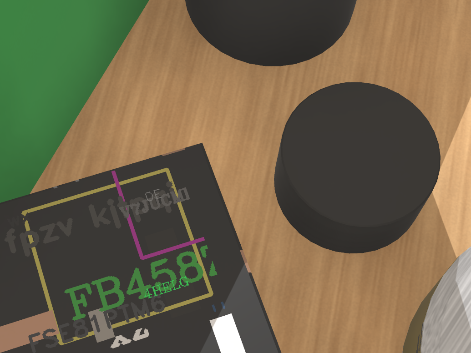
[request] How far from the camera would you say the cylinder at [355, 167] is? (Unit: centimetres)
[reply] About 28.2 cm.
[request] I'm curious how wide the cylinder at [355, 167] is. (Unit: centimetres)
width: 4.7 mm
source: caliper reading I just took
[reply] About 4.7 cm, going by the photo. Is 4.7 mm a typo?
